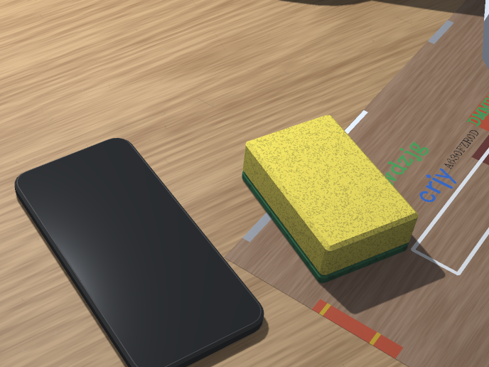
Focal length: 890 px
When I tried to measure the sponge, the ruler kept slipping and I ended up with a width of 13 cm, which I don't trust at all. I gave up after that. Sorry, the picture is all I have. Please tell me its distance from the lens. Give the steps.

Real size ≈ 6.3 cm
Edges: (280, 230), (372, 162)
Size in the image = √((372 - 280)² + (230 - 162)²) = 114 px
Distance from the camera = focal length × real size / size in the image = 890 × 6.3 / 114 = 49.2 cm
